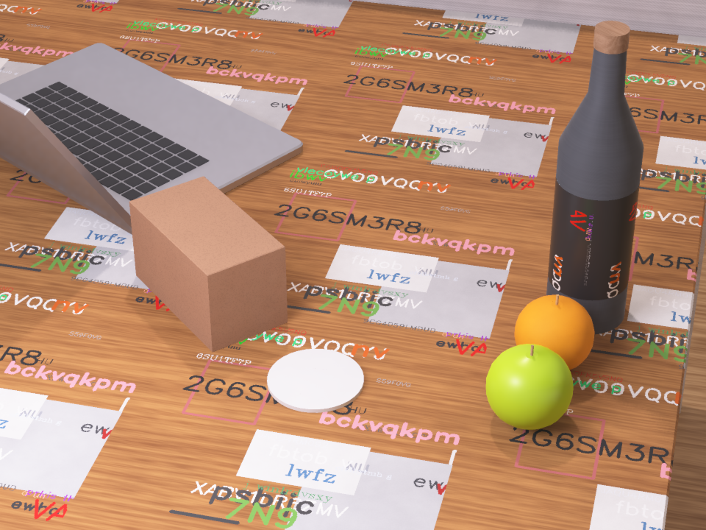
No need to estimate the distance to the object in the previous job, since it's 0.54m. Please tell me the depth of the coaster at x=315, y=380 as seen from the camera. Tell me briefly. Measured from the camera, the coaster at x=315, y=380 is 1.48m away.
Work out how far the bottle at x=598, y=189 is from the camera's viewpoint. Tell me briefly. Measured from the camera, the bottle at x=598, y=189 is 1.46m away.
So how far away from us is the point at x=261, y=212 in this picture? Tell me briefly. In camera coordinates, the point at x=261, y=212 has a depth of 1.72m.
